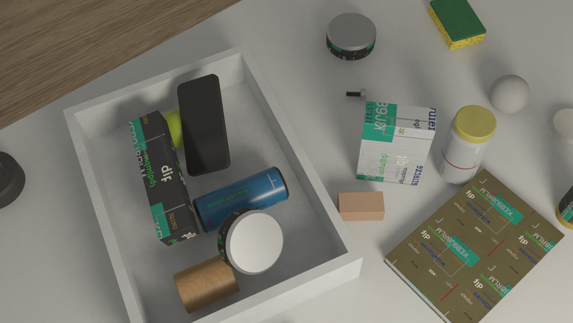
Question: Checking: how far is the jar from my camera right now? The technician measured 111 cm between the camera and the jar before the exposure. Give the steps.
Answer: Depth = 111.0 cm (your figure)
So the depth is 111.0 cm.
